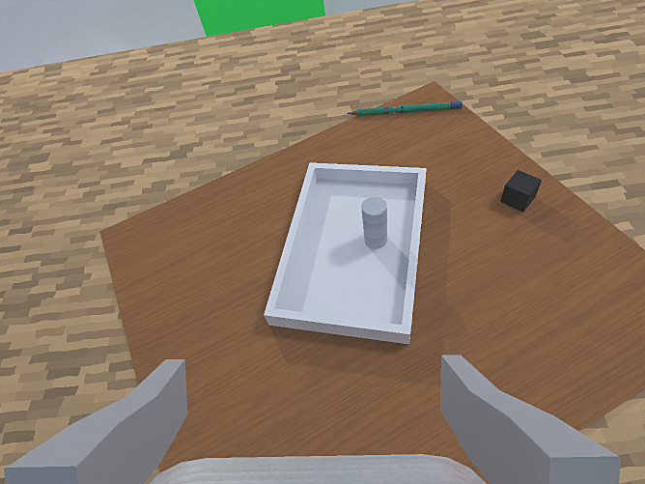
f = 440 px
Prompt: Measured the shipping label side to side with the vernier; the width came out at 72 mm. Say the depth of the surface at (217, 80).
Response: 664 mm.

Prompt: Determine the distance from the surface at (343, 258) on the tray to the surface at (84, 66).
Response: 601 mm.

